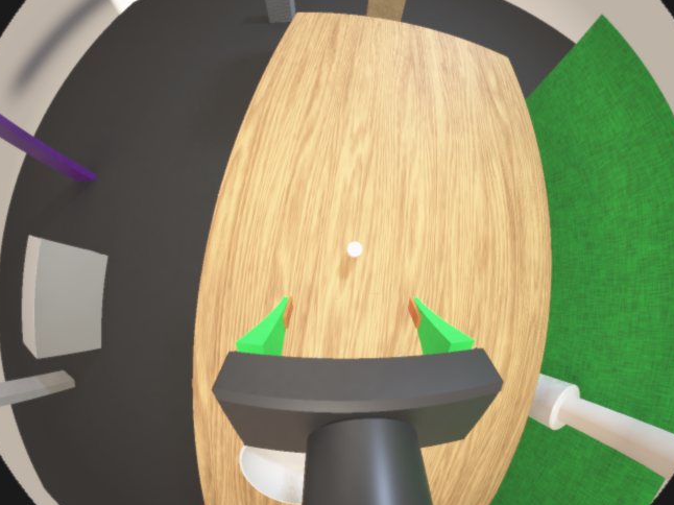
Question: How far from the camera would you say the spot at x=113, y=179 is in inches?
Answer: Approximately 45.3 inches.

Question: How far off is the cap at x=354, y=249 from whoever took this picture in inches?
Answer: About 11.3 inches from the camera.

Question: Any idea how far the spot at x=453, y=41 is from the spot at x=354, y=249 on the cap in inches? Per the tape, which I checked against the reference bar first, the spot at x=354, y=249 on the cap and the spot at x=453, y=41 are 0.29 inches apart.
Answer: 0.29 inches can't be right. It looks like about 21.1 inches.

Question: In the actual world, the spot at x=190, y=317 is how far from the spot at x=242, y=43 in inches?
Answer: Somewhere around 75.1 inches.

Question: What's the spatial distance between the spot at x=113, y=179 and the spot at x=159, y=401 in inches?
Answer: 55.5 inches

